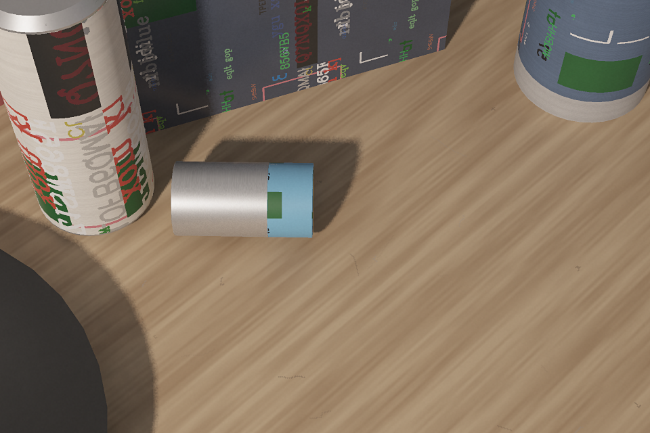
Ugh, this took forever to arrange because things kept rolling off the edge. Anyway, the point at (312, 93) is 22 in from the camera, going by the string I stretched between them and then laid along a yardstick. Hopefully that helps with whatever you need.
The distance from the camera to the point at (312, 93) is 22 in.
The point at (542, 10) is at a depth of 20.2 in.
